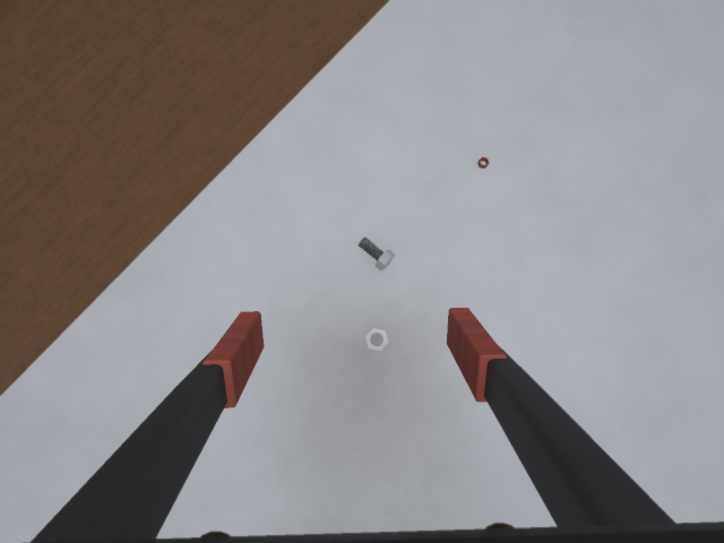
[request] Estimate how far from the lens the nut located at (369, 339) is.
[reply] 340 mm
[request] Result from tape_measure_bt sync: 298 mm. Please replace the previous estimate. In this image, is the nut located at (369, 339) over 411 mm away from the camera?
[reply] no
